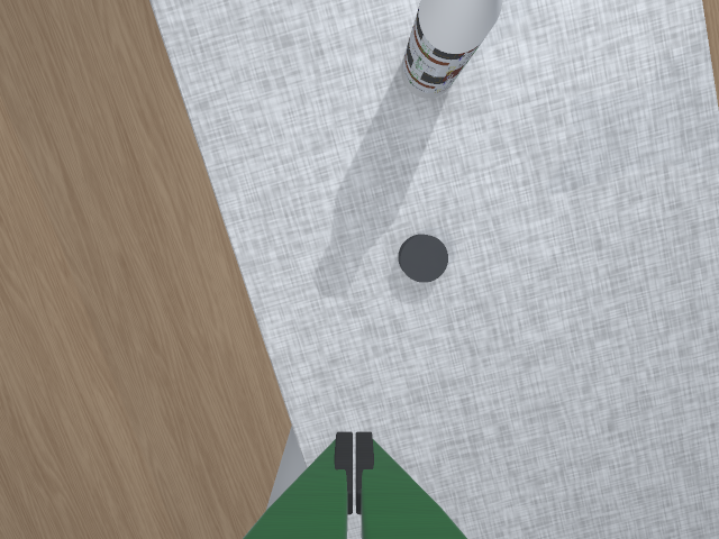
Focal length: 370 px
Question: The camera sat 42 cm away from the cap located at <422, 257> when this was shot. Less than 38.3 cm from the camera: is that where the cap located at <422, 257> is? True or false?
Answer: false

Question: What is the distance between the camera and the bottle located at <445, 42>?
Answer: That's 29.2 cm.

